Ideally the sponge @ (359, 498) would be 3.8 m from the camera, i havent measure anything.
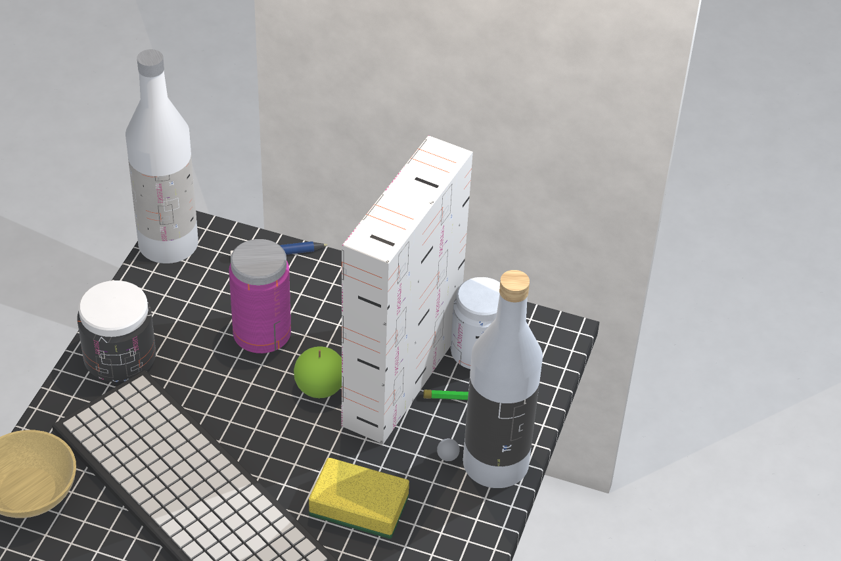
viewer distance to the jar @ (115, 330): 2 m
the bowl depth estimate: 2 m
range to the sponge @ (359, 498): 1.9 m
